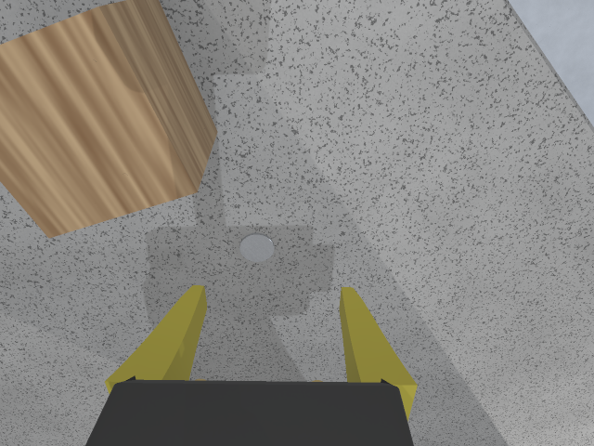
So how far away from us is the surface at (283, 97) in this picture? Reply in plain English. Depth: 6.4 in.
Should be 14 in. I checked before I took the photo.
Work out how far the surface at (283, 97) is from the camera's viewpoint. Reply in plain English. The answer is 14 in.
